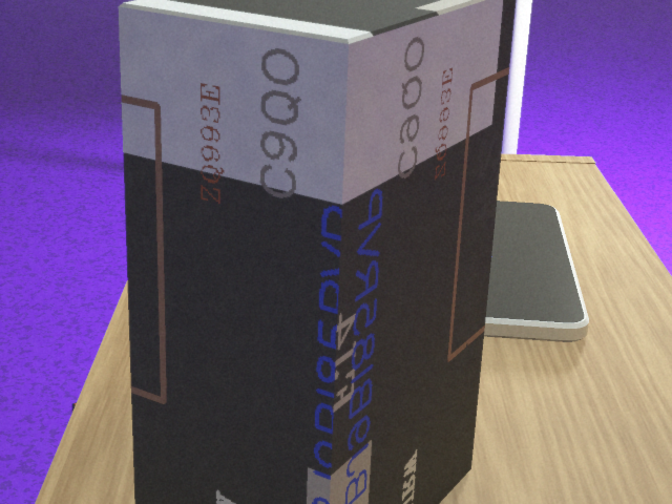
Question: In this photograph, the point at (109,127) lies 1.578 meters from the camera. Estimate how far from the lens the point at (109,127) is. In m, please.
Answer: 1.578

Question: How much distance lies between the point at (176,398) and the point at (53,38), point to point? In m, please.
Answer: 1.965

